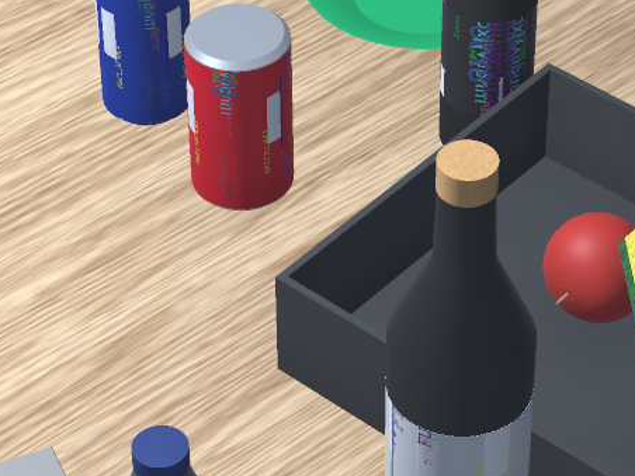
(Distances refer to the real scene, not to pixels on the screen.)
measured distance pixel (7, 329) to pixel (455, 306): 0.4 m.
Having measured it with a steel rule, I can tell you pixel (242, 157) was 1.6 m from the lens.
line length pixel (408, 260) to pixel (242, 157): 0.12 m.
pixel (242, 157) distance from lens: 1.6 m.
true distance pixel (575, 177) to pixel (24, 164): 0.35 m.
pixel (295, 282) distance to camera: 1.48 m.
